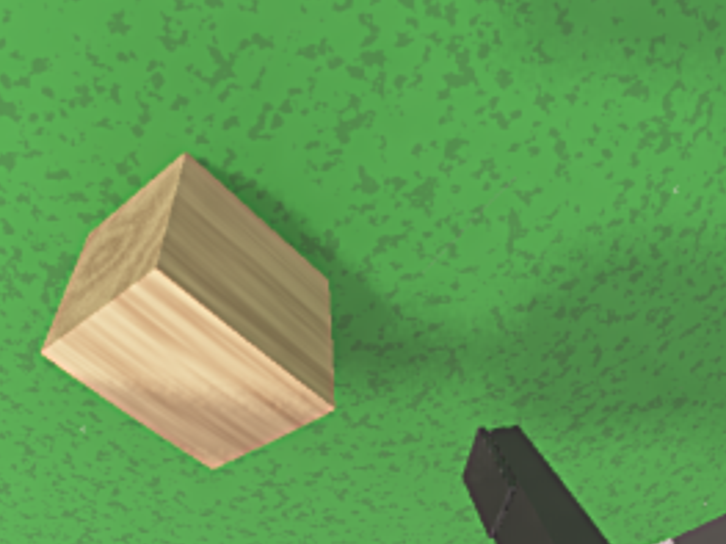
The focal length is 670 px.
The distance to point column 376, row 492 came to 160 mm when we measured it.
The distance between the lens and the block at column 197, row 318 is 81 mm.
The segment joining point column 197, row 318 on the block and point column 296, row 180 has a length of 31 mm.
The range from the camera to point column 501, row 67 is 94 mm.
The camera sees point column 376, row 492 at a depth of 160 mm.
